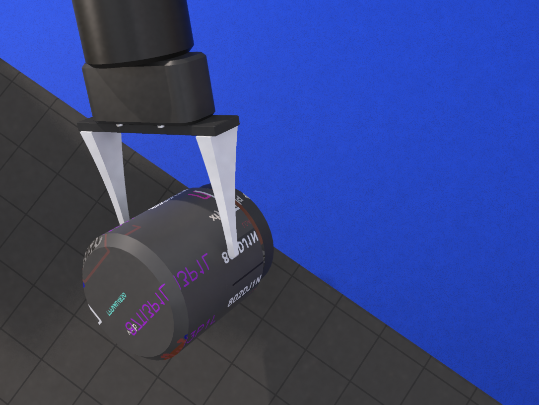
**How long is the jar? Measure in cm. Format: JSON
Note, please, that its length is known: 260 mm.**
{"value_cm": 26}

